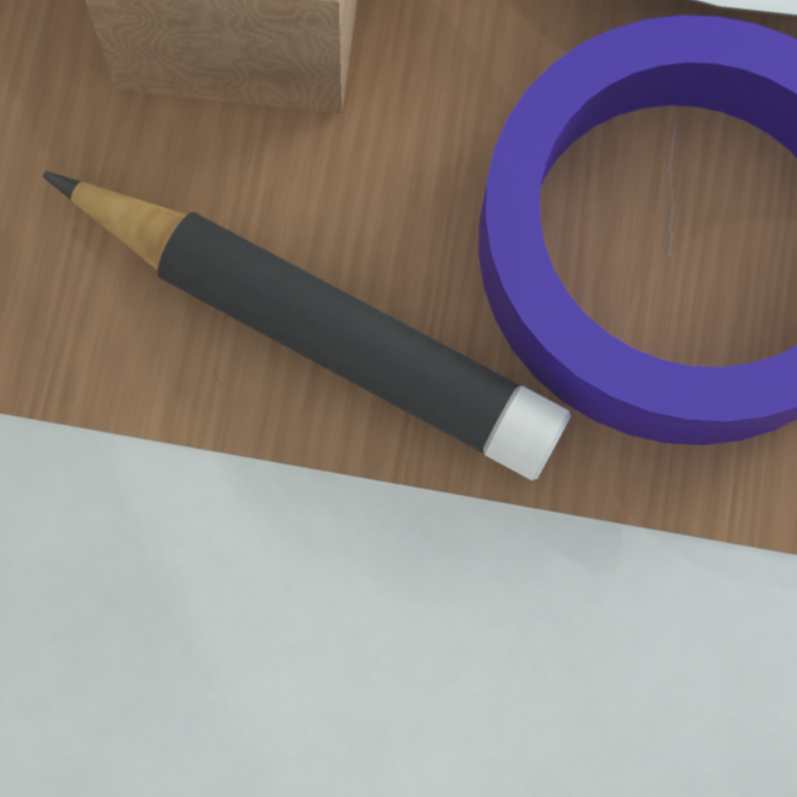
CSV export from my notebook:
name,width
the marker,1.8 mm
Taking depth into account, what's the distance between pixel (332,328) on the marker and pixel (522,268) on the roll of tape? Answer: 4.6 centimeters
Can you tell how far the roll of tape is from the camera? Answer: 35.5 centimeters
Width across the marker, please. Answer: It looks closer to 1.8 centimeters, so I'd double-check that 1.8 mm.
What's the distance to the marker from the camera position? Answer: 35.9 centimeters
